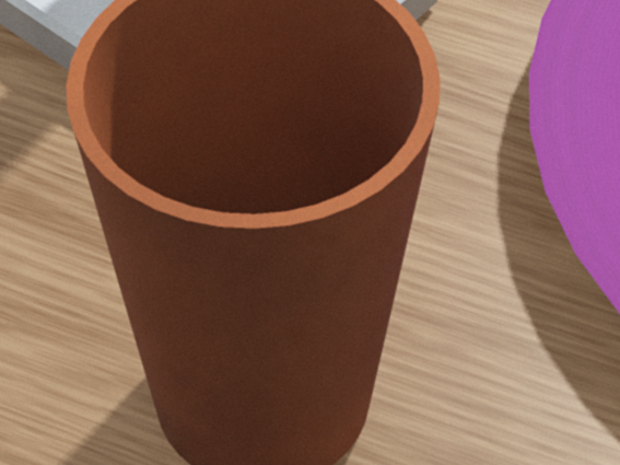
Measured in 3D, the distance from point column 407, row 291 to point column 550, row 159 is 4.5cm.
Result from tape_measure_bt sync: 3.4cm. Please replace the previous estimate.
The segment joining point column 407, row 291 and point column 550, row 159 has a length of 3.4cm.
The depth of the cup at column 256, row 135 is 29.7cm.
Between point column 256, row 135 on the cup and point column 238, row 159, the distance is 0.6cm.
